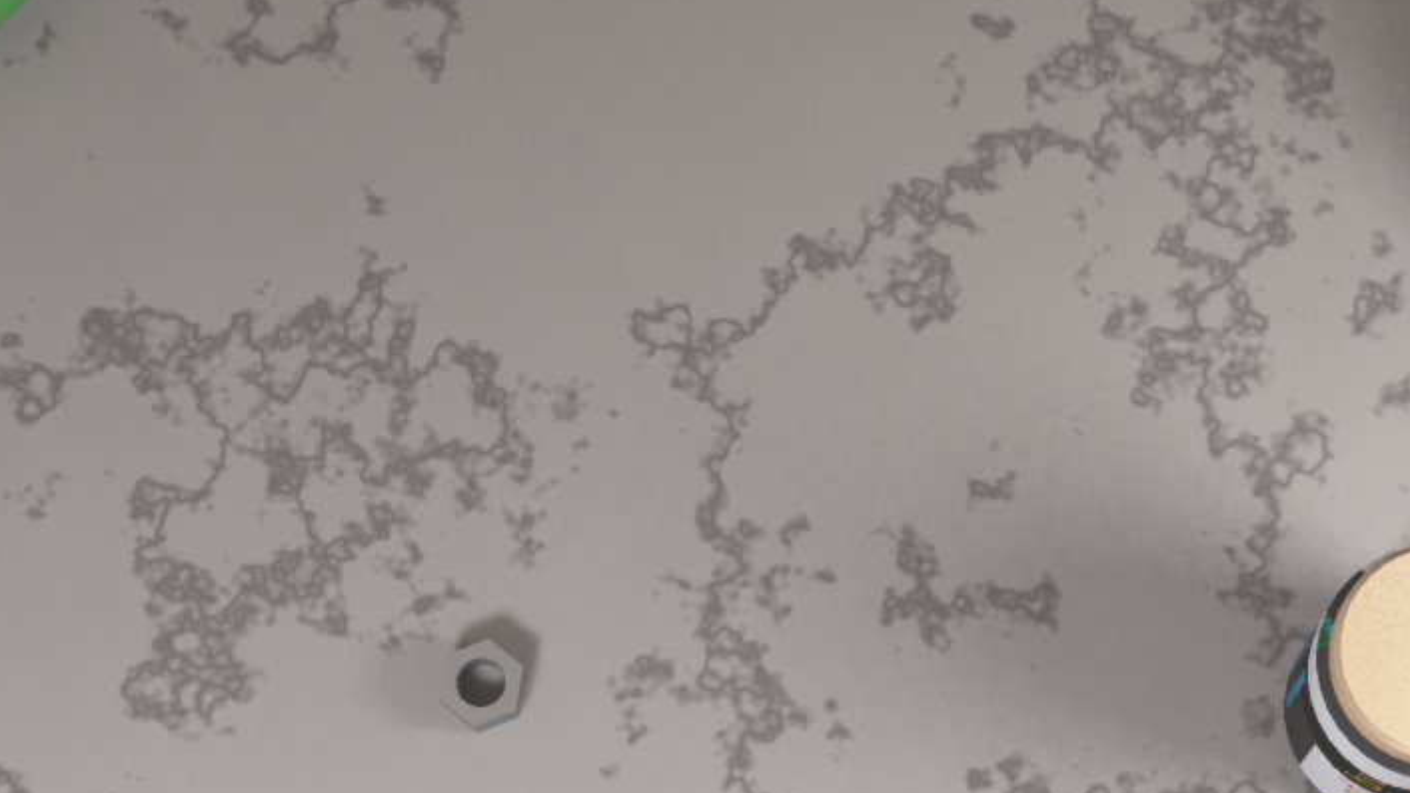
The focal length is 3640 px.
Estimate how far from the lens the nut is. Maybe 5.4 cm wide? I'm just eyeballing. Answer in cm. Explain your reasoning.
Physical span ≈ 3.0 cm
Endpoints: (446, 656), (517, 713)
Span in the image = √((517 − 446)² + (713 − 656)²) = 91 px
Depth = focal length × physical span ÷ span in the image = 3640 × 3.0 ÷ 91 = 120.0 cm
